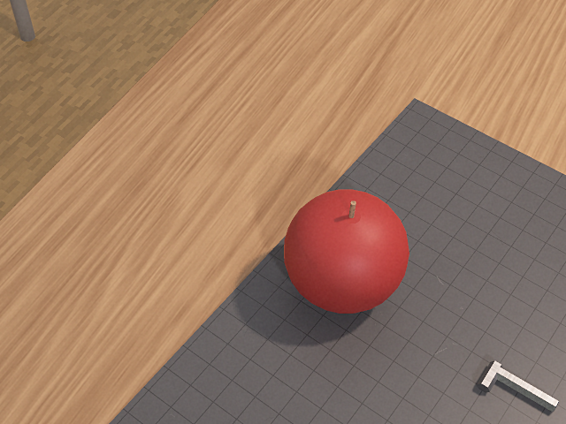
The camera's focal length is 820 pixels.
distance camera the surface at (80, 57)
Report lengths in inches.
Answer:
Approx. 60 inches.
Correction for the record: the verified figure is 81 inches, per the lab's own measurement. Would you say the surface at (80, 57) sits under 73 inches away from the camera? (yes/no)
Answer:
No.
